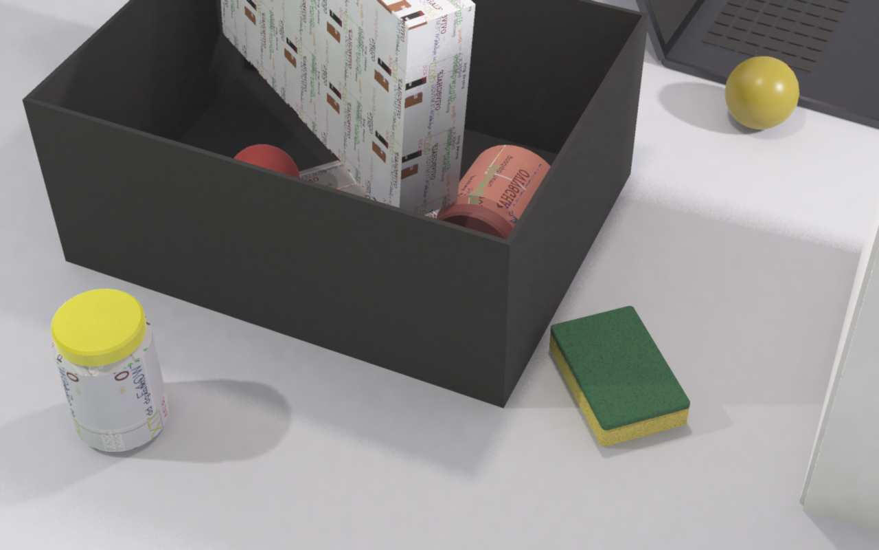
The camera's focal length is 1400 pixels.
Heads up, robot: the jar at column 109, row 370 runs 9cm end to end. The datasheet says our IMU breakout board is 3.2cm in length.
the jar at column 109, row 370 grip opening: 5cm
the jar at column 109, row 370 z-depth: 72.2cm
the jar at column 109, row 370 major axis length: 9cm
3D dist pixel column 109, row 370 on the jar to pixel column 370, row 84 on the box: 20.7cm
